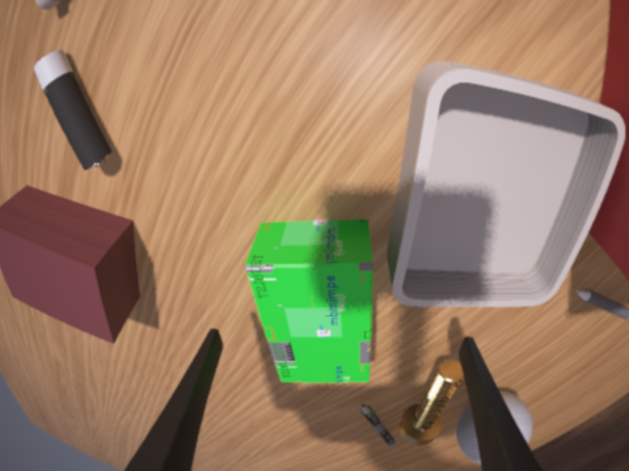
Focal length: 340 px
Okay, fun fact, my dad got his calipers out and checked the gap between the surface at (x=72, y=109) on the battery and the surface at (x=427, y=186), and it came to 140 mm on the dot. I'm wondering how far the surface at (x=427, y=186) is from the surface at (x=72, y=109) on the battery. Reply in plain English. The 3D distance between the surface at (x=72, y=109) on the battery and the surface at (x=427, y=186) comes to 140 mm.
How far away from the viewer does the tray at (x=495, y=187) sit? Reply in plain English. Measured from the camera, the tray at (x=495, y=187) is 117 mm away.
